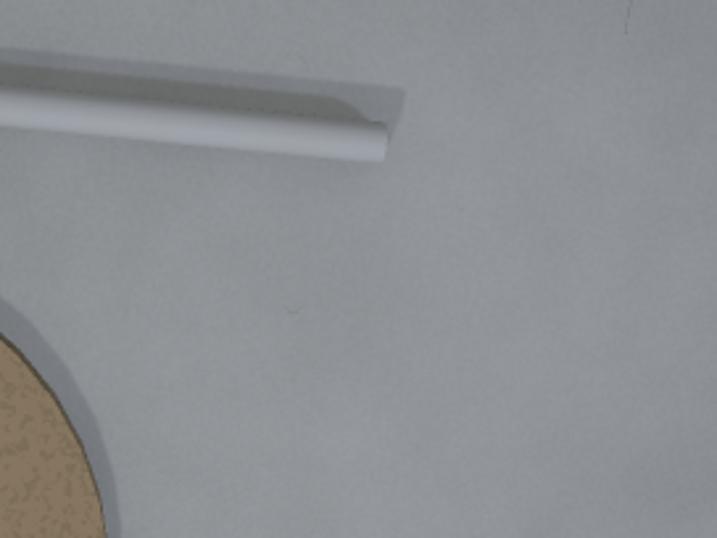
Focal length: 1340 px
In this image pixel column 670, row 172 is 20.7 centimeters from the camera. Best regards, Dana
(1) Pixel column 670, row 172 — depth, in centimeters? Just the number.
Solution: 20.7
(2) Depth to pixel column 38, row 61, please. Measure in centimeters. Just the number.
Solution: 19.1
